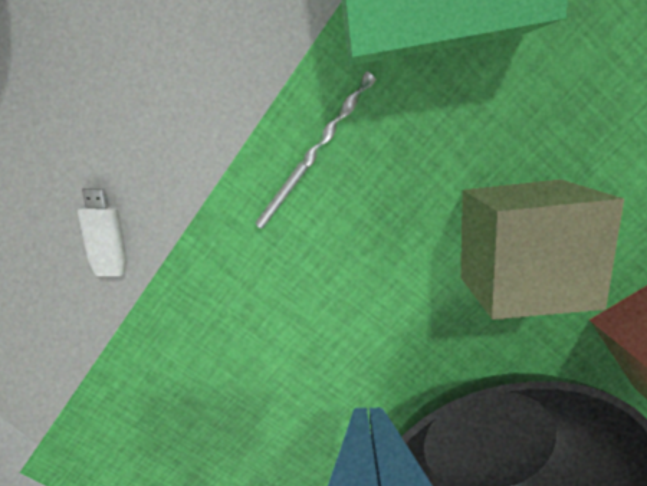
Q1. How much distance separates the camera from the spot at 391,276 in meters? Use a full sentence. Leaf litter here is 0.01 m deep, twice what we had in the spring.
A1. The distance between the lens and the spot at 391,276 is 0.17 m.

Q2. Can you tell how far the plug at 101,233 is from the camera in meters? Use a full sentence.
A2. The plug at 101,233 is at a depth of 0.16 m.

